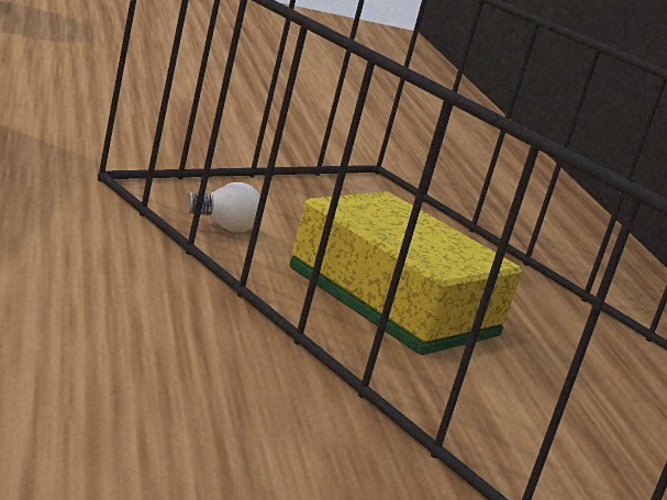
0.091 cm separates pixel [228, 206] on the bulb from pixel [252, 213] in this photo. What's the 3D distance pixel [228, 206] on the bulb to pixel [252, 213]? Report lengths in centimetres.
That 0.091 cm doesn't fit this picture. I'd estimate 1.3 cm.
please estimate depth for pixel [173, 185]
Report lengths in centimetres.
Roughly 66.5 cm
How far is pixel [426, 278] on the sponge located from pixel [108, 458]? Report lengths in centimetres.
Roughly 18.4 cm
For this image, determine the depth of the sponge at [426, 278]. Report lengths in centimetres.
Roughly 53.3 cm
